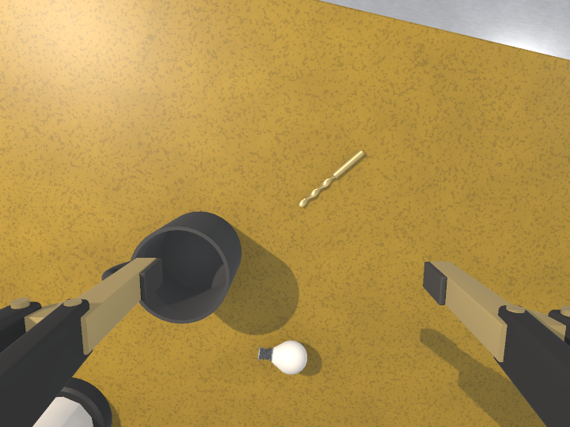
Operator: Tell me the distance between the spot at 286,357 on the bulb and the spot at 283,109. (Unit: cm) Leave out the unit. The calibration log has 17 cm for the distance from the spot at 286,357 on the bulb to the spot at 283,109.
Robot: 17
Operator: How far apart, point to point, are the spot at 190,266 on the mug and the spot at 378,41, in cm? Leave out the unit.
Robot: 20
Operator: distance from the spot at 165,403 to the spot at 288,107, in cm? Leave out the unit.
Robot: 24
